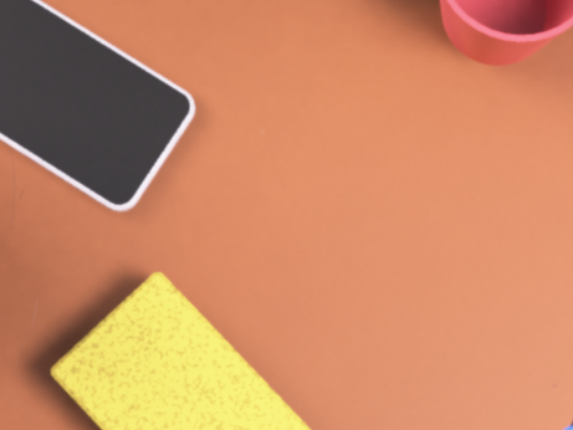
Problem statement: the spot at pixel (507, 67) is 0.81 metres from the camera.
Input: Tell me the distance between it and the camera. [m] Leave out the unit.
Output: 0.81
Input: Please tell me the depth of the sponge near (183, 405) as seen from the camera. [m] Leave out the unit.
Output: 0.753
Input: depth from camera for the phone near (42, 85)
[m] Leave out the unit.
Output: 0.798
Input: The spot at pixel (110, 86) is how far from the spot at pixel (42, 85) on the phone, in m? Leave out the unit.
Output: 0.027
